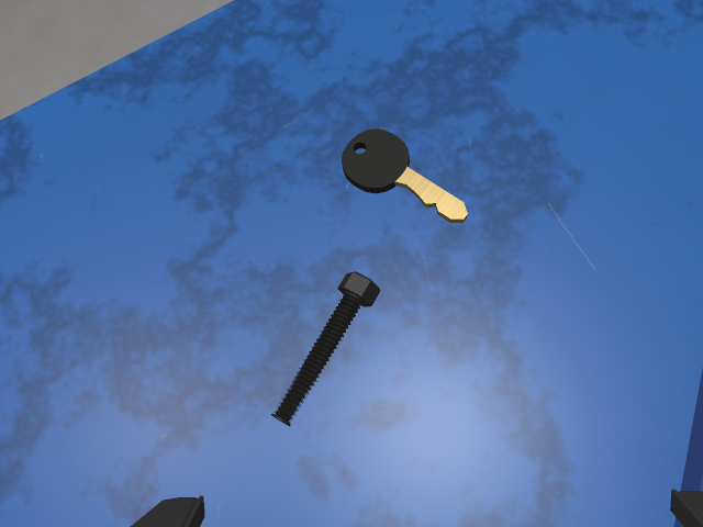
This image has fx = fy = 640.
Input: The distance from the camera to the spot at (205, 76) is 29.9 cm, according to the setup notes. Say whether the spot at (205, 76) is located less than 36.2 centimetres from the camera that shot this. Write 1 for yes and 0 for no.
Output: 1
